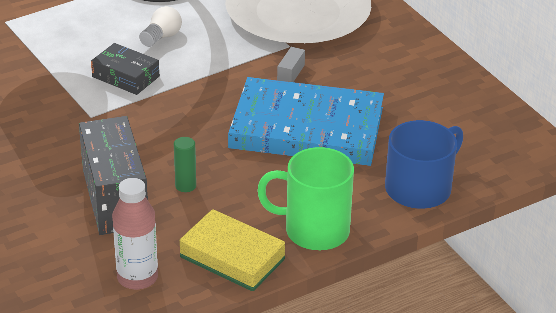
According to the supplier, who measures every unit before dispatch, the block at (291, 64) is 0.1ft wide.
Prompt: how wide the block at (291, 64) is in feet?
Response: 0.1

